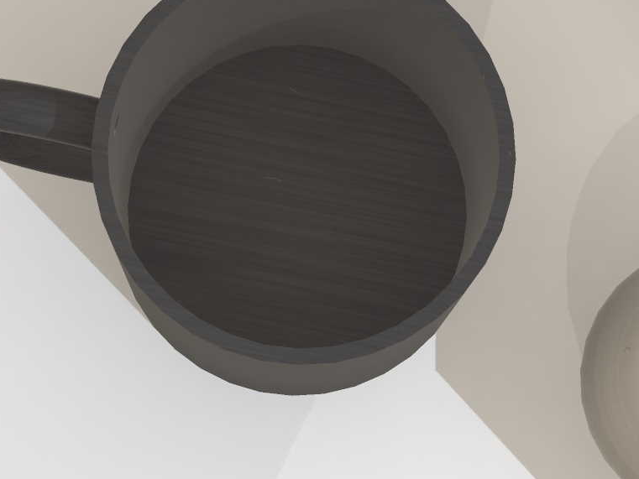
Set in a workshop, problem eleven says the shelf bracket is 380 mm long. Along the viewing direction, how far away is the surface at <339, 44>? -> around 567 mm
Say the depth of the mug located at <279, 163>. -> around 569 mm
